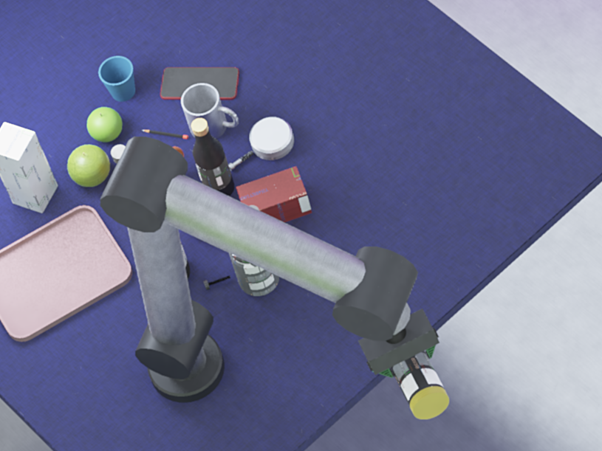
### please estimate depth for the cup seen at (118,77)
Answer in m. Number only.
5.16

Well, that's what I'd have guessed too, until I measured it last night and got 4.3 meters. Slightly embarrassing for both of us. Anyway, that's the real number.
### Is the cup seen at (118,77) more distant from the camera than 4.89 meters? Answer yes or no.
No.

